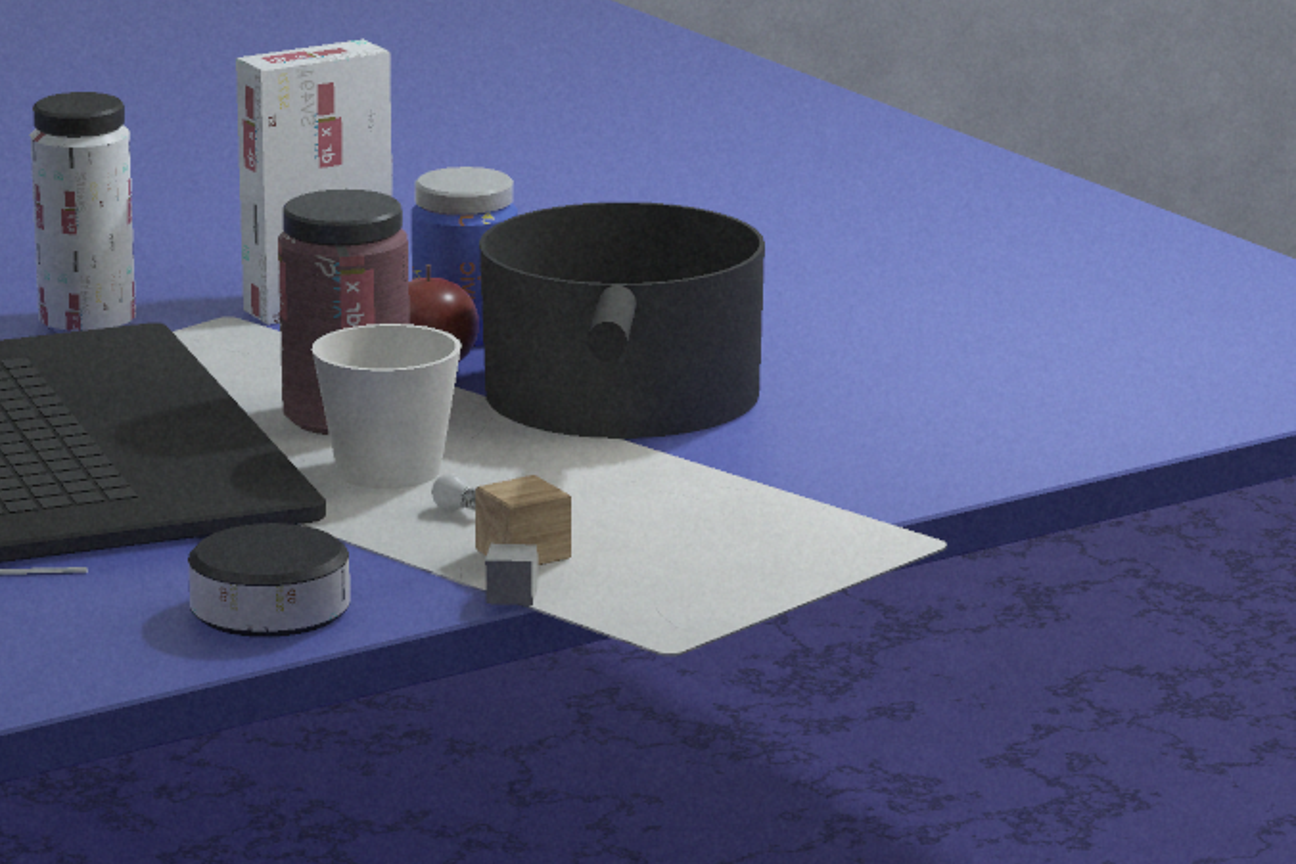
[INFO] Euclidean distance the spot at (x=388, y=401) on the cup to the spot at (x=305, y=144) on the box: 0.34m
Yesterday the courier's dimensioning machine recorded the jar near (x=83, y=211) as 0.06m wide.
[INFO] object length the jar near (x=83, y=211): 0.15m
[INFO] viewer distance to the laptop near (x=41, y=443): 2.73m
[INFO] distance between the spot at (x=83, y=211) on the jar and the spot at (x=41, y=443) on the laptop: 0.25m
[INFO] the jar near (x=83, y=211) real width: 0.06m
